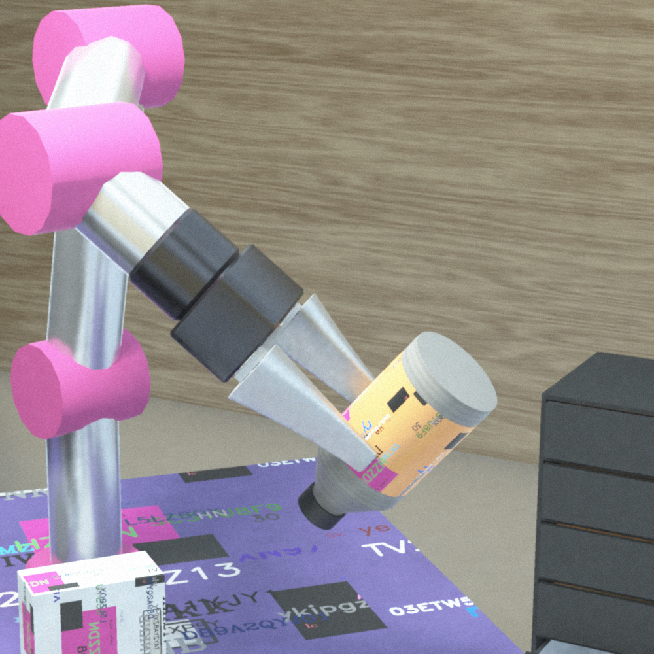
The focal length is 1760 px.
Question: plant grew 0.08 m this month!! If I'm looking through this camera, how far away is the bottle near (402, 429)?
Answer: Roughly 1.075 m from the viewpoint.

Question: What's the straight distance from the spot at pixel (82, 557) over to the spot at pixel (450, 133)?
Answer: I'd say 2.88 m.

